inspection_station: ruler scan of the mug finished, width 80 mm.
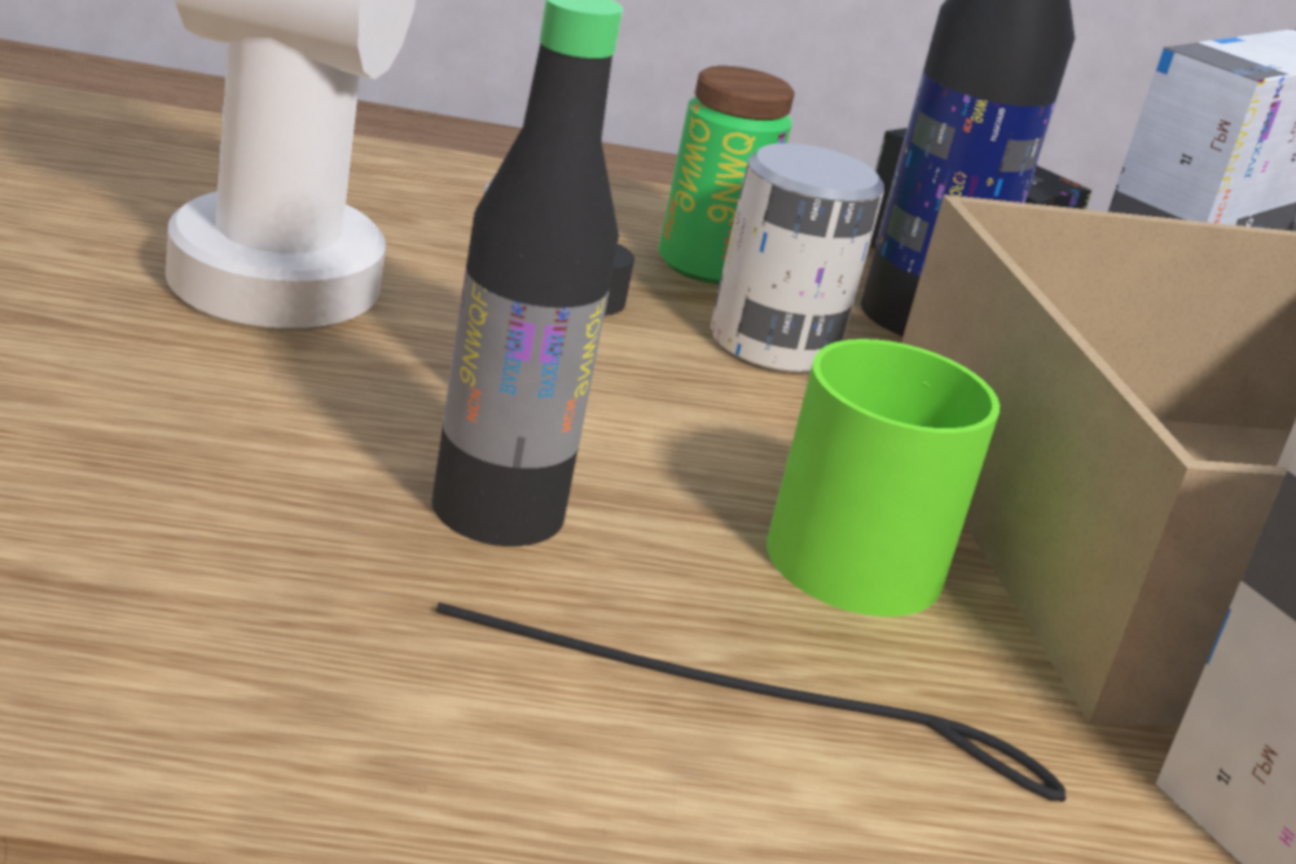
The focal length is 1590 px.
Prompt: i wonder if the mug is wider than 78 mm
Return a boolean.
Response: true

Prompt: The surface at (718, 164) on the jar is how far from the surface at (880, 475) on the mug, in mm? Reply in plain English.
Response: 333 mm

